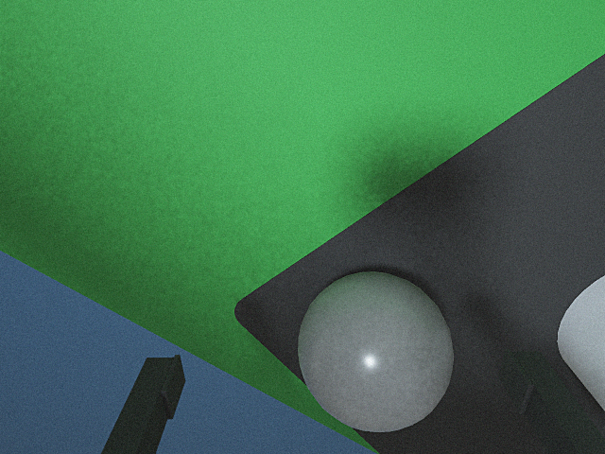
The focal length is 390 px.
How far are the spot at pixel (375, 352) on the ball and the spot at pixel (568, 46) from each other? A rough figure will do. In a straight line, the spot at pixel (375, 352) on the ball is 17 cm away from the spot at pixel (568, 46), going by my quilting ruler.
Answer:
17 cm
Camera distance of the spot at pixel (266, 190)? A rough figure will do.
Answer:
roughly 22 cm
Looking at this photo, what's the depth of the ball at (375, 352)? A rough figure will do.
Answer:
roughly 17 cm
